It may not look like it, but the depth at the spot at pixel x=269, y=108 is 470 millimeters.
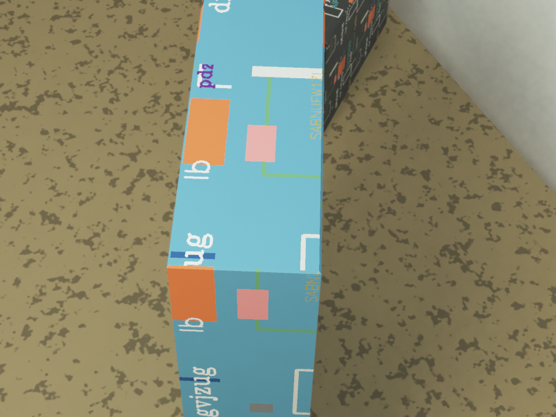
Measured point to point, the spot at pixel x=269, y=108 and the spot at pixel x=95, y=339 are 410 millimeters apart.
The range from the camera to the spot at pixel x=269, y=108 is 470 millimeters.
